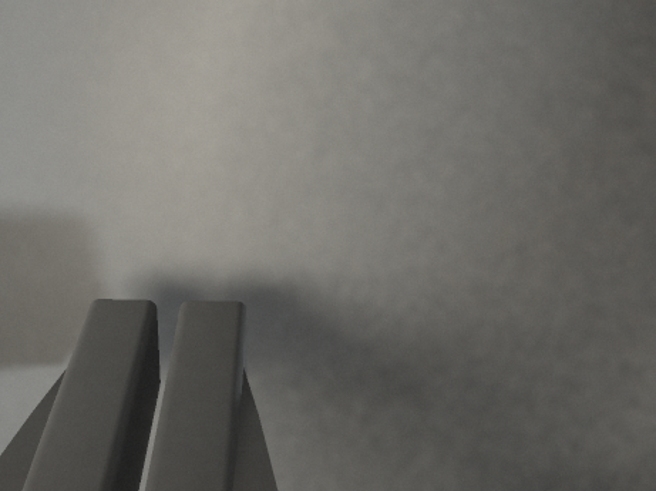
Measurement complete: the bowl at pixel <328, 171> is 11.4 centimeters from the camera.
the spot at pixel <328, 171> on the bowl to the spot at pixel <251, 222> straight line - 1.2 centimeters
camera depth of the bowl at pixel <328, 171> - 11.4 centimeters
